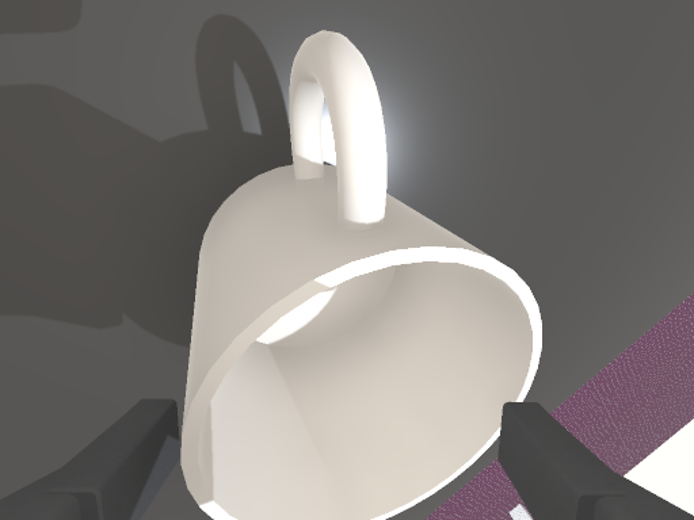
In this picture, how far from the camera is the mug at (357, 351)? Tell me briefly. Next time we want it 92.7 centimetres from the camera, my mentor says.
Around 15.6 centimetres.
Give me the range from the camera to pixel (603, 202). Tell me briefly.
Estimated at 19.6 centimetres.
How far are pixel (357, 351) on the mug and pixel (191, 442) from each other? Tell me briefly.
approx 9.9 centimetres
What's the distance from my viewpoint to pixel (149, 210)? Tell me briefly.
Maybe 12 centimetres.
